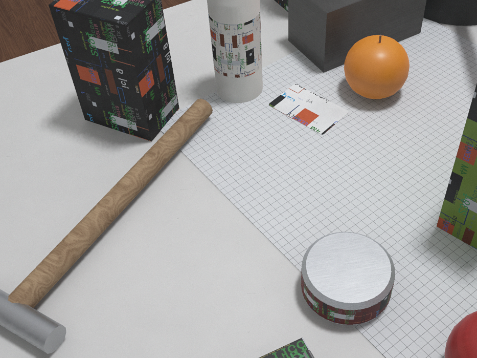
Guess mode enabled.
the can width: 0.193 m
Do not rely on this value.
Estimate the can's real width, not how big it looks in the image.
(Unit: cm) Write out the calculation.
Distance ≈ 55.8 cm
Endpoints: (301, 275), (393, 281)
Span in the image = √((393 − 301)² + (281 − 275)²) = 92 px
Focal length ≈ 620 px
Actual span = distance × span in the image ÷ focal length = 55.8 × 92 ÷ 620 = 8.3 cm
